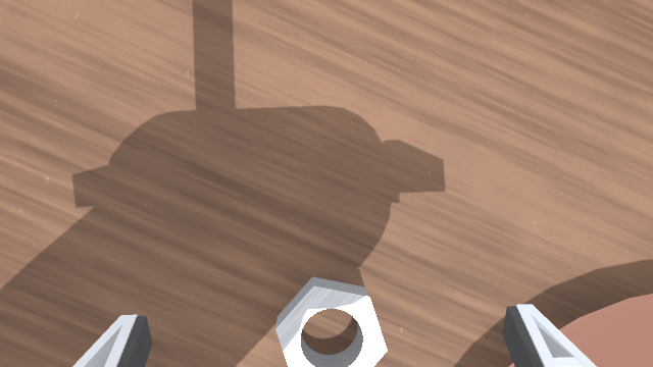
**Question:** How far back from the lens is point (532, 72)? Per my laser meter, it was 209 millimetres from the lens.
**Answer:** 209 millimetres

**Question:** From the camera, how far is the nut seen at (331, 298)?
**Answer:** 189 millimetres

